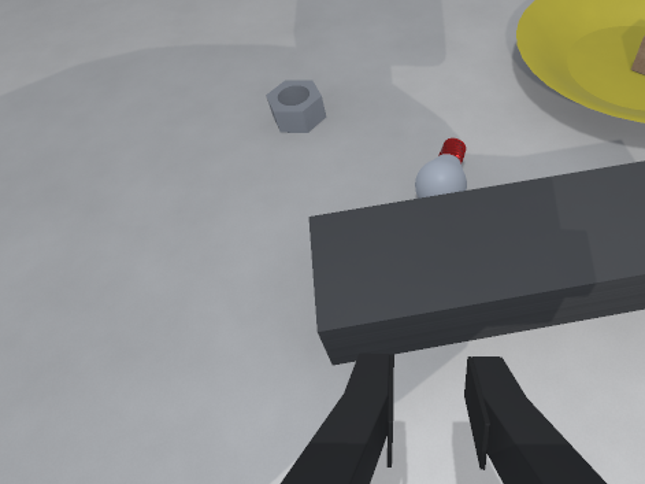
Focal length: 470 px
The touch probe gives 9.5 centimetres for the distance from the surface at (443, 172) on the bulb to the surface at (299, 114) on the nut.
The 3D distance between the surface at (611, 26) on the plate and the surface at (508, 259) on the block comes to 21.7 centimetres.
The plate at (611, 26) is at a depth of 28 centimetres.
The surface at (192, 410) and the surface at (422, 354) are 9 centimetres apart.
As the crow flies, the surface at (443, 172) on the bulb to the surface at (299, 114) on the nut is 9.5 centimetres.
